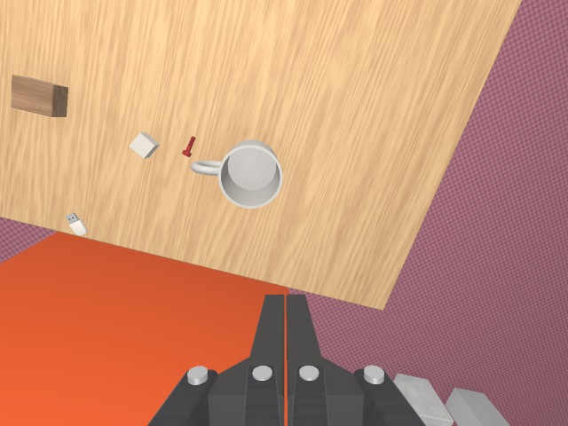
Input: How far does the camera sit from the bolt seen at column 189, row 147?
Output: 41.4 cm
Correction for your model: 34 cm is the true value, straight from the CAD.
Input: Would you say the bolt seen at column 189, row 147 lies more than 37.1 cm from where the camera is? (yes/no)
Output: no
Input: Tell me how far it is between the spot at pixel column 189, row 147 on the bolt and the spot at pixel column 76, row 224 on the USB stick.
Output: 15.6 cm
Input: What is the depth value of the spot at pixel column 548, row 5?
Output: 95 cm
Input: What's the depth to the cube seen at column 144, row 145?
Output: 32.5 cm
